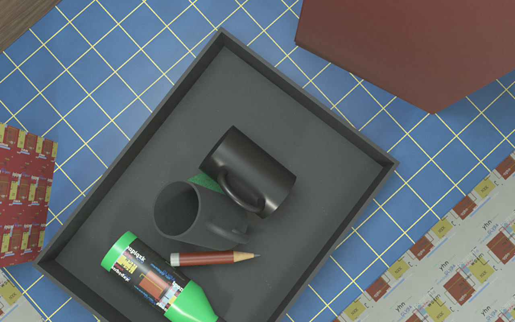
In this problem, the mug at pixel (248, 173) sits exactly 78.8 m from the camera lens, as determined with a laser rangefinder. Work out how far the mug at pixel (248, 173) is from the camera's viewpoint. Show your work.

78.8 m can't be right, so I'll go by the picture.
Physical size ≈ 11.1 cm
Opposite edges: (213, 147), (281, 202)
Apparent size = sqrt((281 - 213)^2 + (202 - 147)^2) = 87 px
Focal length ≈ 620 px
Distance = focal length * physical size / apparent size = 620 * 11.1 / 87 = 79.1 cm
